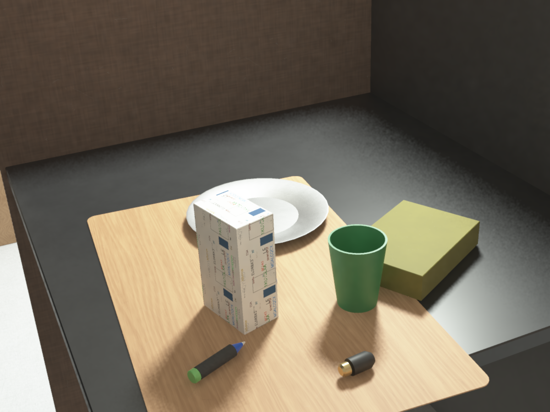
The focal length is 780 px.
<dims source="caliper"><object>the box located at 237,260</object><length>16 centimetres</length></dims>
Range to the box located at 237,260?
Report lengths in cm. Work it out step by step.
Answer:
Physical span: about 16.0 cm (given)
Edges: (231, 191), (246, 333)
Span in pixels = sqrt((246 - 231)^2 + (333 - 191)^2) = 143 px
Distance from the camera = focal length * physical span / span in pixels = 780 * 16.0 / 143 = 87.3 cm
